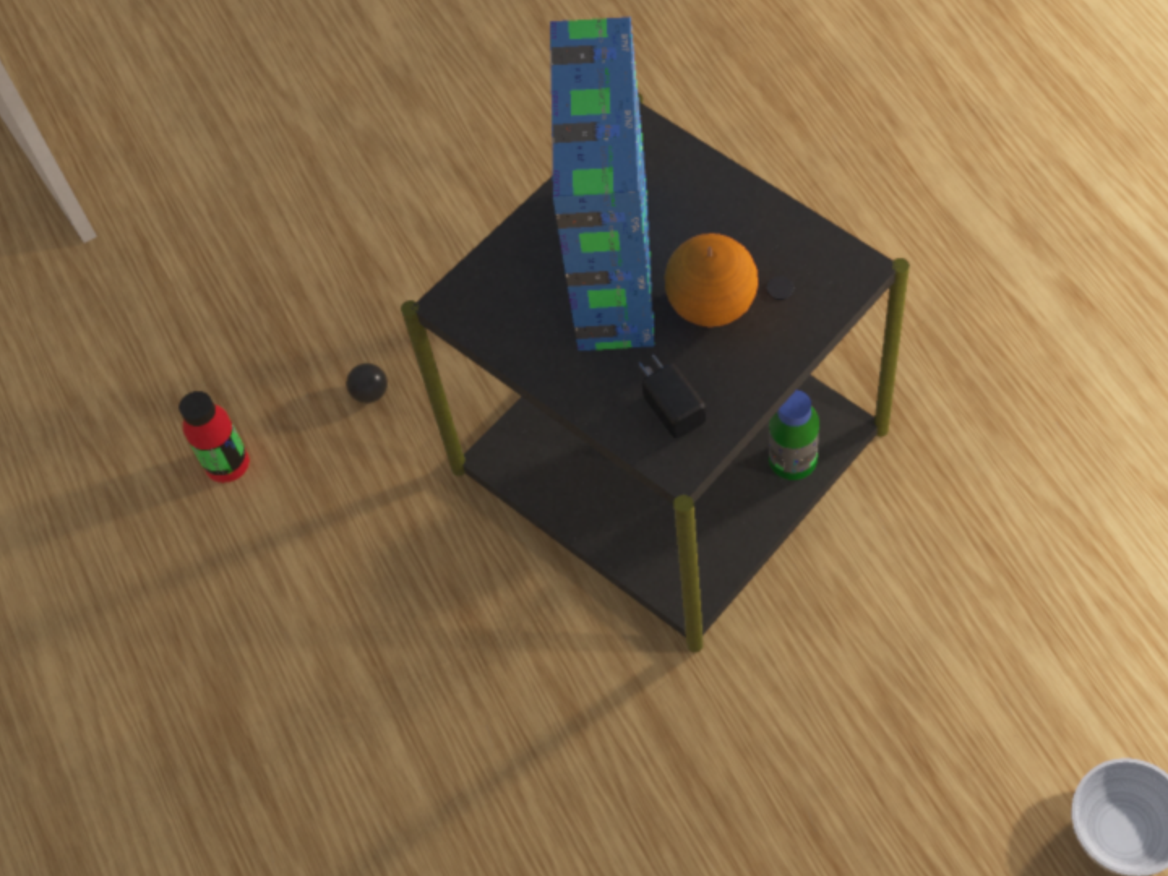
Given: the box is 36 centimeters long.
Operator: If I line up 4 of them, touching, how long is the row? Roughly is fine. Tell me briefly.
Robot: Going by the figure you gave, it's 144 centimeters.
